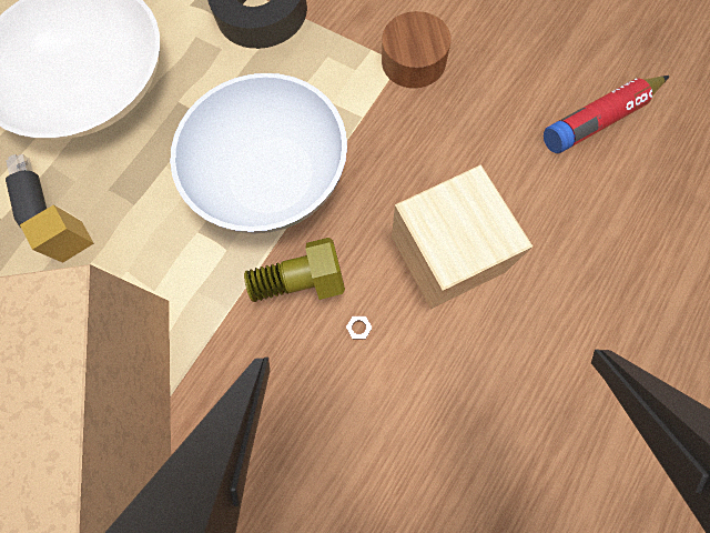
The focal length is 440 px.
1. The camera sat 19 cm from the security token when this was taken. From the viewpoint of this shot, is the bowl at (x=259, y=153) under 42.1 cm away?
yes
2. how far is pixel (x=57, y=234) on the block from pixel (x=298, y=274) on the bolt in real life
about 14.7 cm
